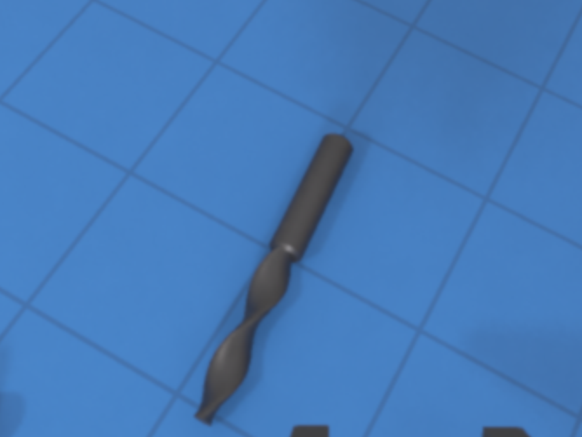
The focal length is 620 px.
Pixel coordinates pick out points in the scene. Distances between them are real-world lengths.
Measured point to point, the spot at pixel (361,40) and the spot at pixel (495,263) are 0.08 m apart.
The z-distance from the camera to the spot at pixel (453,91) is 0.189 m.
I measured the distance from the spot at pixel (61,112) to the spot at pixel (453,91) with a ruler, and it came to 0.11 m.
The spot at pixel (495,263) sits 0.16 m from the camera.
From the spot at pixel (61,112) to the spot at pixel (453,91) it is 0.11 m.
